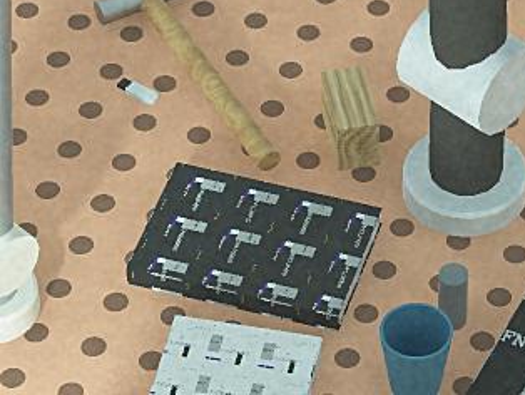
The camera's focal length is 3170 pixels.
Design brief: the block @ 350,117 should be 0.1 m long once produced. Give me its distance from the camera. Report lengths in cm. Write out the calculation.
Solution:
Physical size ≈ 10.3 cm
Edges: (338, 69), (363, 167)
Size in pixels = sqrt((363 - 338)^2 + (167 - 69)^2) = 101 px
Depth = focal length * physical size / size in pixels = 3170 * 10.3 / 101 = 323.3 cm
